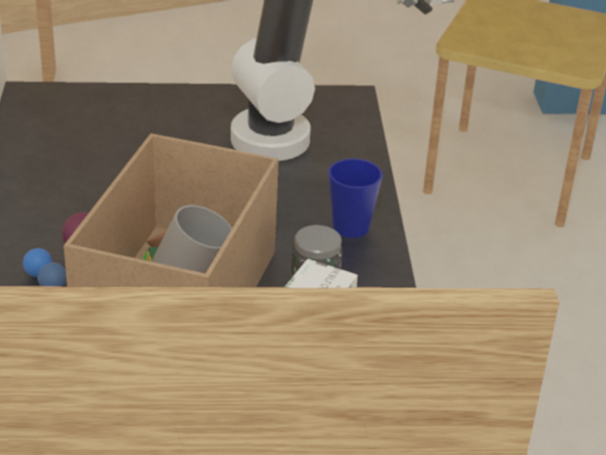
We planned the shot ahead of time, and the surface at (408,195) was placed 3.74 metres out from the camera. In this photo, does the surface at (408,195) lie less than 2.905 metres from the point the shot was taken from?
Nope
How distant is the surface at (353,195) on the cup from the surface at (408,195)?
I get 1.751 metres.
